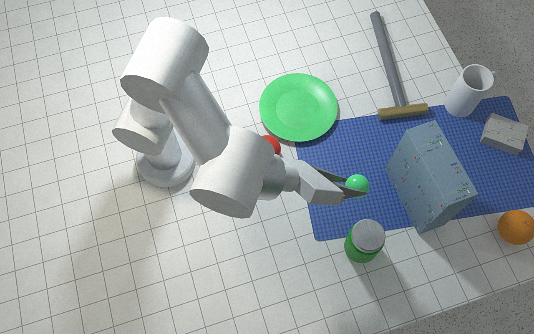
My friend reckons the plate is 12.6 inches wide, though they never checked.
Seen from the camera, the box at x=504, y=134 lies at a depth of 43.2 inches.
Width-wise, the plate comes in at 7 inches.
